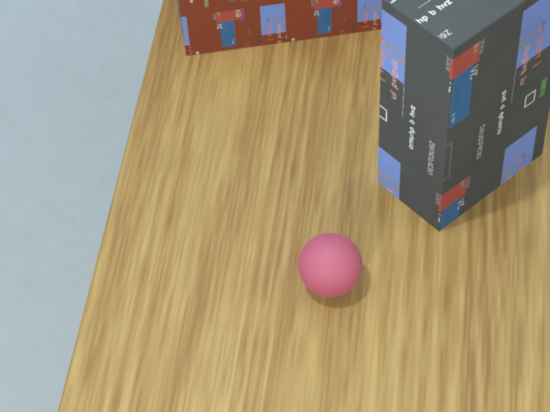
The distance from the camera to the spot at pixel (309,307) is 85.6 cm.
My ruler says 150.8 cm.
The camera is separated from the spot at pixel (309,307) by 150.8 cm.
